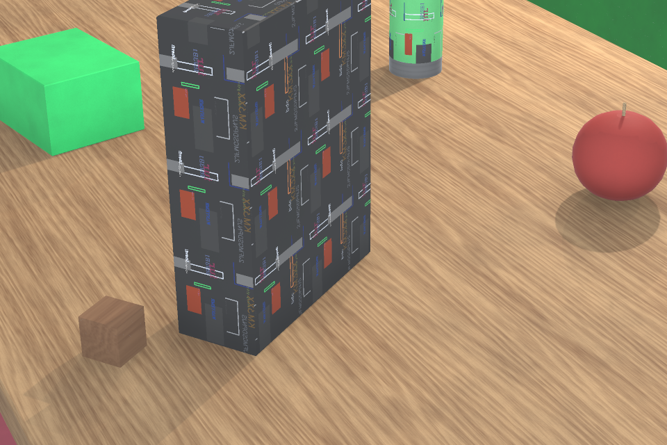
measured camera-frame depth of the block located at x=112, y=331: 33.8 in
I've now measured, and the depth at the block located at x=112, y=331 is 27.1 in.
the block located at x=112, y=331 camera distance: 27.1 in
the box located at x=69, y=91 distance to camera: 35.9 in
